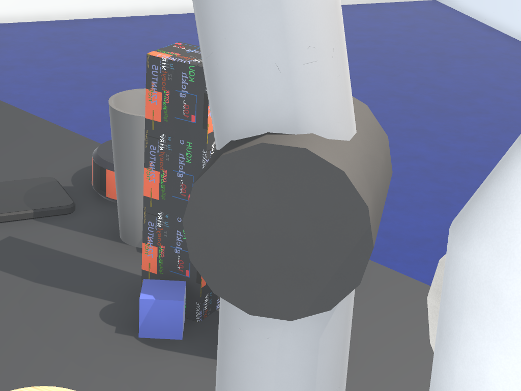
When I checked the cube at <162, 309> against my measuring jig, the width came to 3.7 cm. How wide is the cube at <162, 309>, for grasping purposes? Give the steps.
Actual size = 3.7 cm (your figure)
So the width is 3.7 cm.
